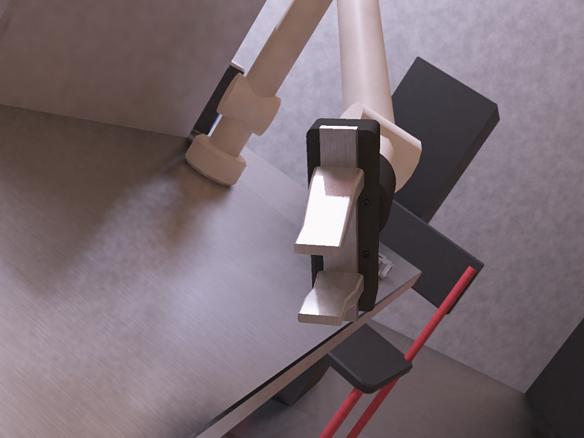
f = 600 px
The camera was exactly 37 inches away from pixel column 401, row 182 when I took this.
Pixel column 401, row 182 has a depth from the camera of 37 inches.
